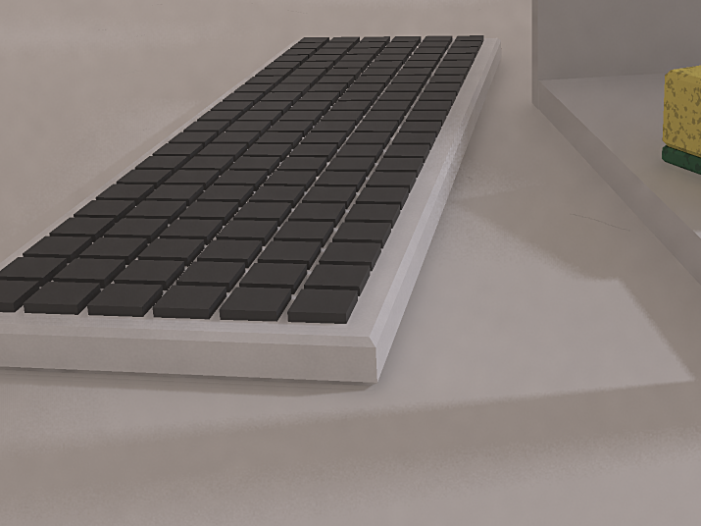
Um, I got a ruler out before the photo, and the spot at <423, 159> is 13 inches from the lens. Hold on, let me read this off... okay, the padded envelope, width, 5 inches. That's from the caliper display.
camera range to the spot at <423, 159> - 13 inches
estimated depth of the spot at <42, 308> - 10 inches
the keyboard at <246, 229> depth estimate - 11 inches
